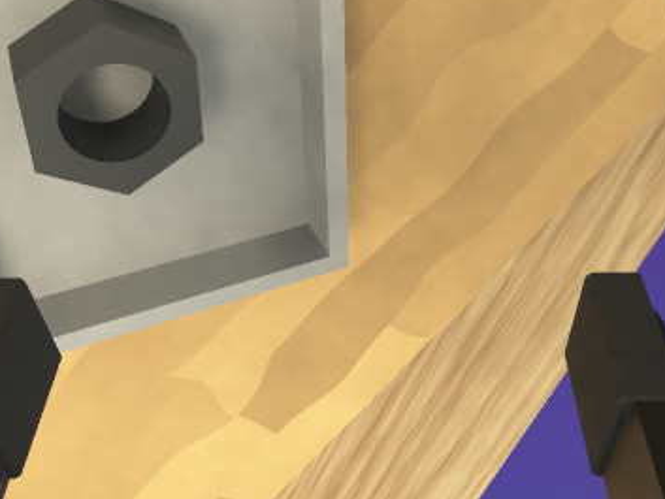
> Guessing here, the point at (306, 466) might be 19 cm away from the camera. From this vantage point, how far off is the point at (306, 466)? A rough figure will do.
roughly 33 cm
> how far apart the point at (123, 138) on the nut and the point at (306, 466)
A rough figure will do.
roughly 18 cm
